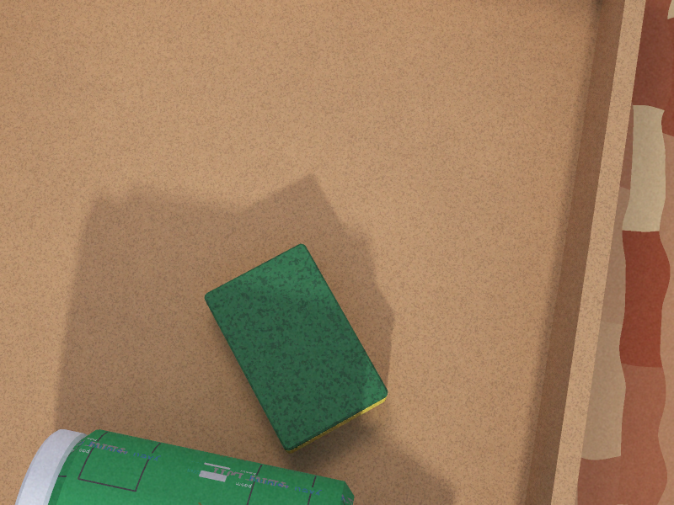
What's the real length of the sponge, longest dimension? Around 97 mm
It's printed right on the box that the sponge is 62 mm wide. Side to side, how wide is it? 62 mm
